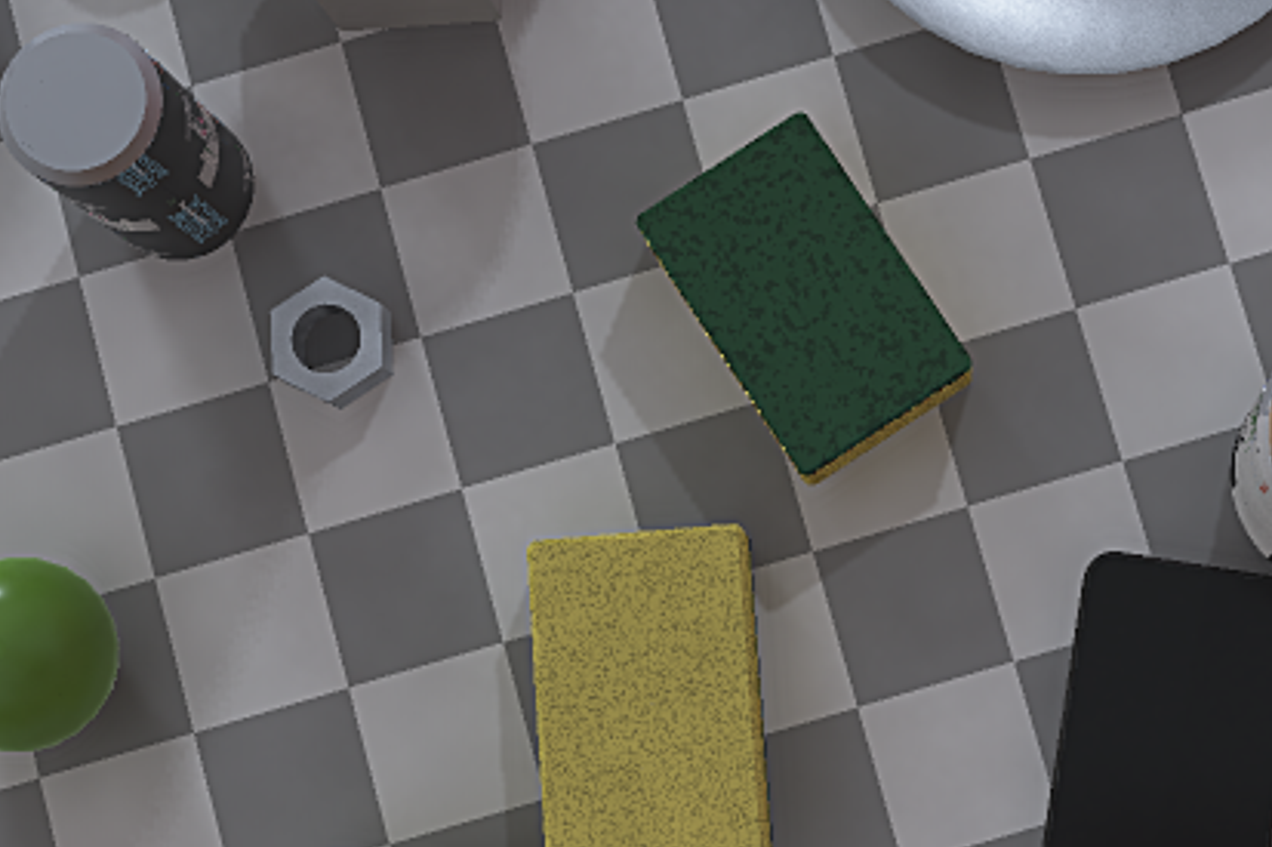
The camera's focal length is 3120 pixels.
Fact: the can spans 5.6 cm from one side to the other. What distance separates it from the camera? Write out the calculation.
Physical span = 5.6 cm (given)
Endpoints: (74, 202), (177, 84)
Span in the image = √((177 - 74)² + (202 - 84)²) = 157 px
Depth = focal length × physical span / span in the image = 3120 × 5.6 / 157 = 111.3 cm
